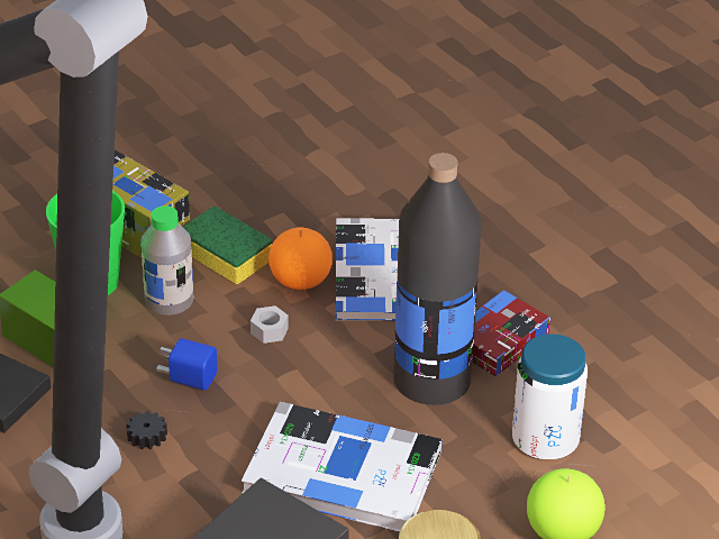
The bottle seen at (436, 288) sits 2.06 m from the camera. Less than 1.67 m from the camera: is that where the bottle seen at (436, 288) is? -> No
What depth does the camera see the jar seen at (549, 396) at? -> 2.04 m
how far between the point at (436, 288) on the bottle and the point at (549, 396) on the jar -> 0.15 m
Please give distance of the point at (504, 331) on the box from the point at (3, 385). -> 0.5 m
